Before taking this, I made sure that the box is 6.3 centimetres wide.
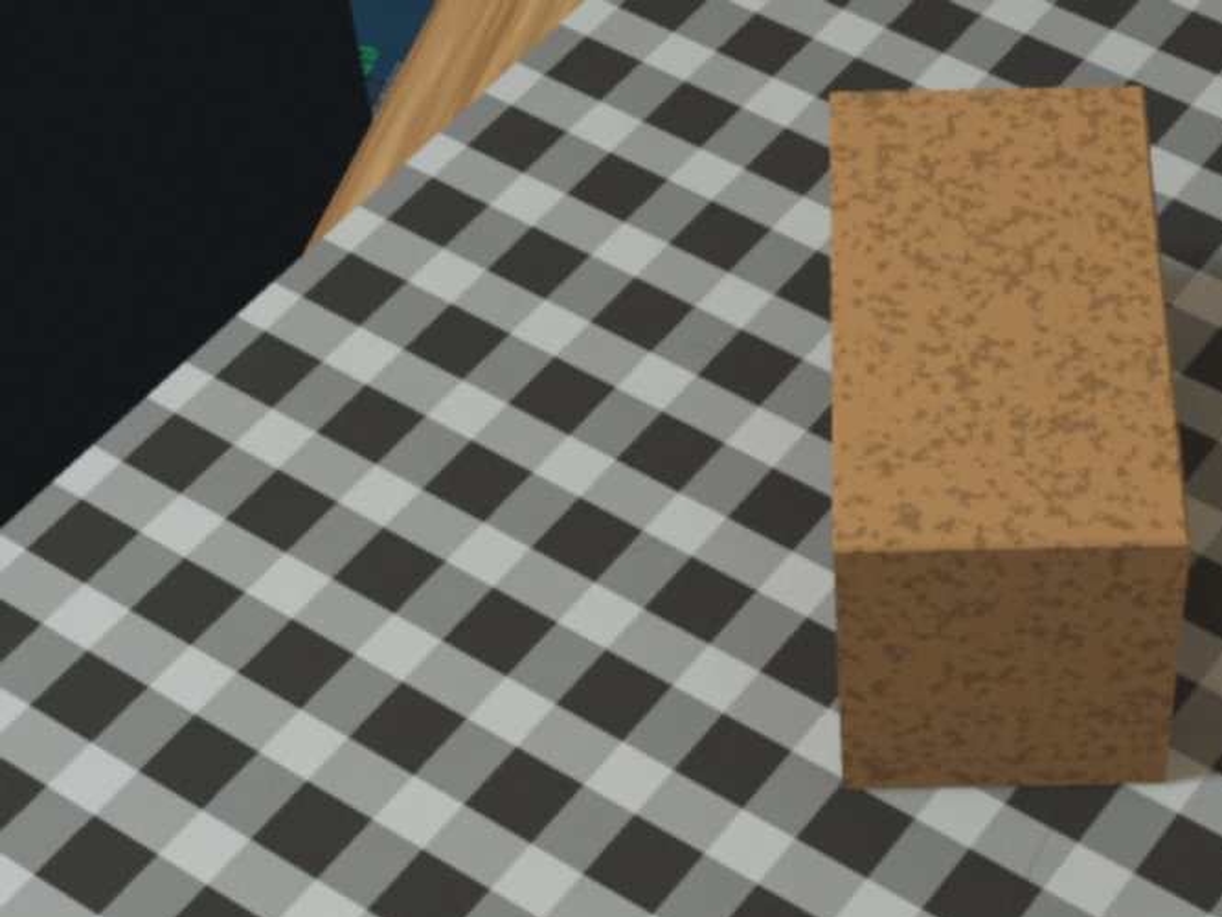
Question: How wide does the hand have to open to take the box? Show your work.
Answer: Physical size ≈ 6.3 cm (your figure)
So the width is 6.3 cm.
